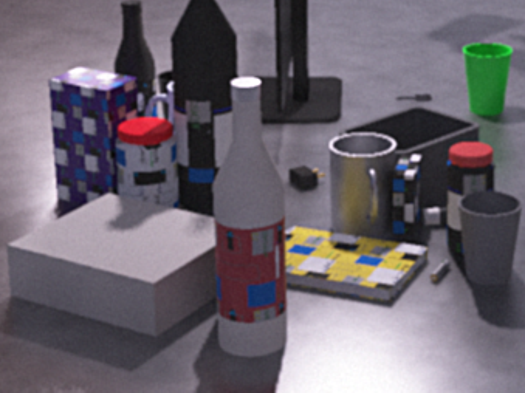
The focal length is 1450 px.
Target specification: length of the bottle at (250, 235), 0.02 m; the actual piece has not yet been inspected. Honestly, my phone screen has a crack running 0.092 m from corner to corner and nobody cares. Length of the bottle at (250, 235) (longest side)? 0.31 m
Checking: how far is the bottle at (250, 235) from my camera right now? 1.54 m
